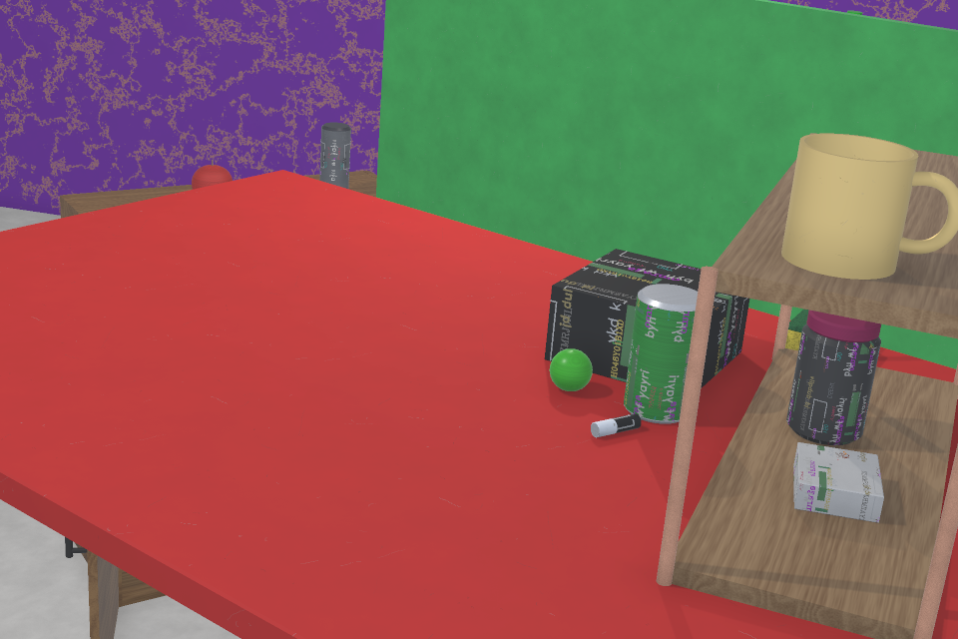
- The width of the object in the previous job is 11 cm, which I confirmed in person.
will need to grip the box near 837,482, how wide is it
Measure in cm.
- roughly 7.2 cm
